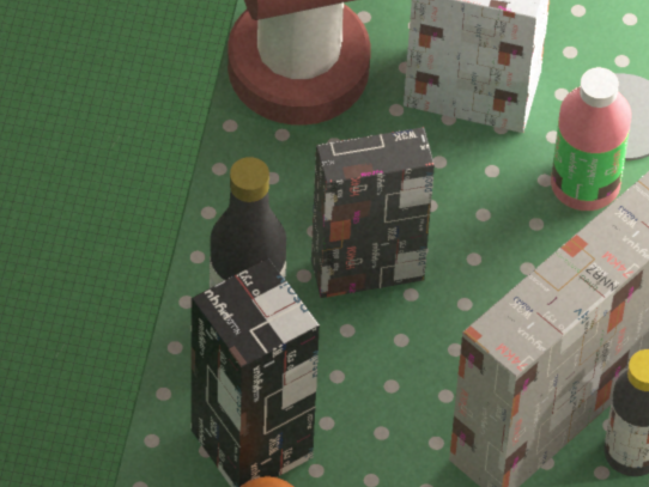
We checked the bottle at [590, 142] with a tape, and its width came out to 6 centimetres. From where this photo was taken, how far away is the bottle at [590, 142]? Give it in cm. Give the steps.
Physical size = 6.0 cm (your figure)
Edge pixels: (557, 134), (626, 144)
Size in pixels = √((626 − 557)² + (144 − 134)²) = 70 px
Focal length ≈ 4190 px
Depth = focal length × physical size / size in pixels = 4190 × 6.0 / 70 = 359.1 cm
